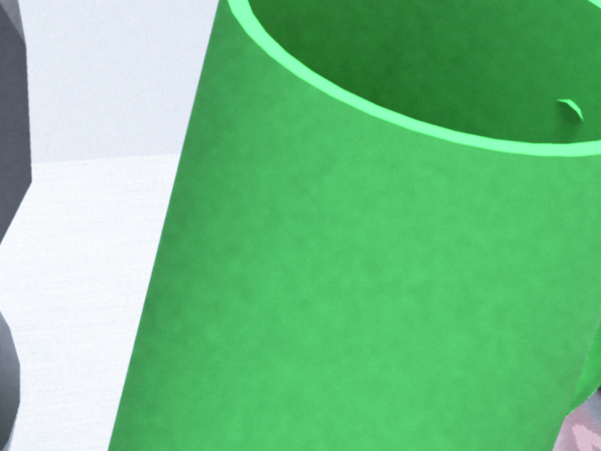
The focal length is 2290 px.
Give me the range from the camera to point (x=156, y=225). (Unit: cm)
Around 48.2 cm
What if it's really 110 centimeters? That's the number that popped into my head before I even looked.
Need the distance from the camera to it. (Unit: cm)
Around 48.2 cm
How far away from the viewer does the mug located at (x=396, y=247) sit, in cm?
Around 31.8 cm
